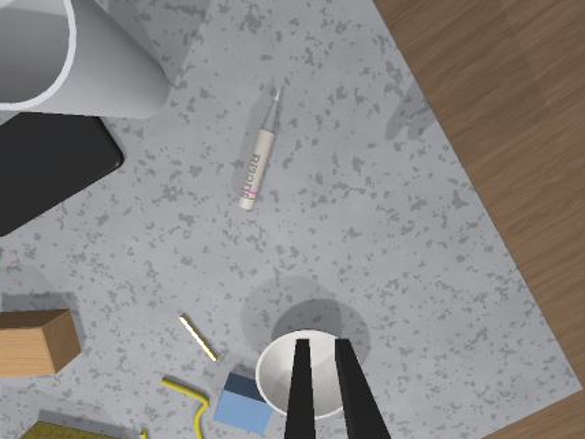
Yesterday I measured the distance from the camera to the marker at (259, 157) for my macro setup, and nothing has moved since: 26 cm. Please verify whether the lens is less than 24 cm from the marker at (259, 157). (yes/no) No.
